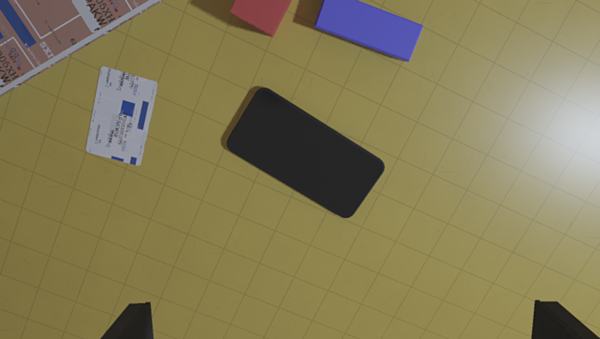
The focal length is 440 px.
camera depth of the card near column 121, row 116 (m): 0.42
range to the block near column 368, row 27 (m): 0.39
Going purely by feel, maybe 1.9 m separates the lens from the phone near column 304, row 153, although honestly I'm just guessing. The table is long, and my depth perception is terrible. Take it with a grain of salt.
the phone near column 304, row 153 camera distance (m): 0.43
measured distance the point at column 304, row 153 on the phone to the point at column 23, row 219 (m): 0.29
